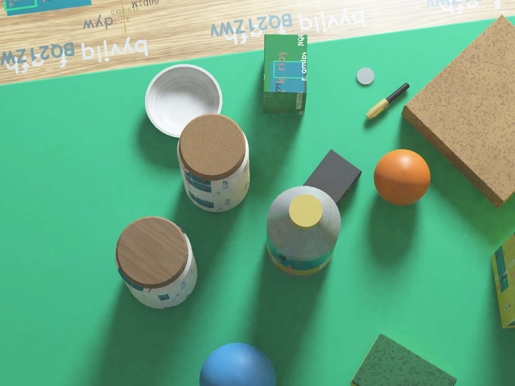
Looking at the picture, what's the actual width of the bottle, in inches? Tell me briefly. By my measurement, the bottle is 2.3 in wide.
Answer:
The answer is 2.3 in.
